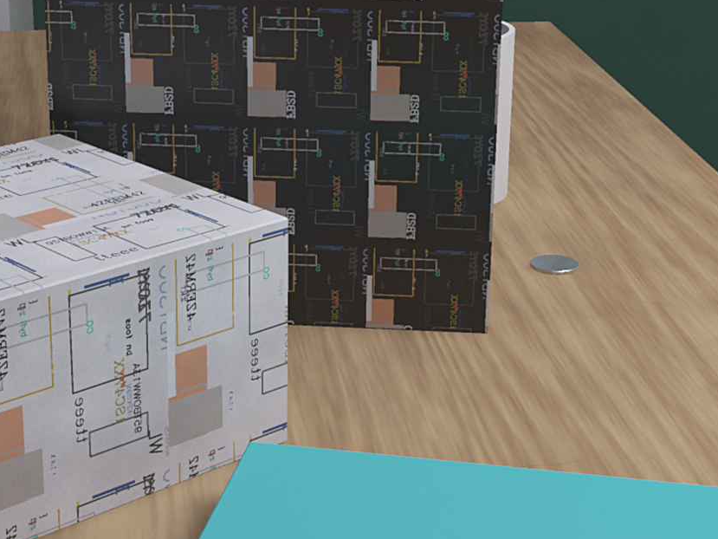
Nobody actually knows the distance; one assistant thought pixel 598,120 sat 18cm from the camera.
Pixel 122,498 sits 63.4cm from the camera.
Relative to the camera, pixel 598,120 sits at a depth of 113.3cm.
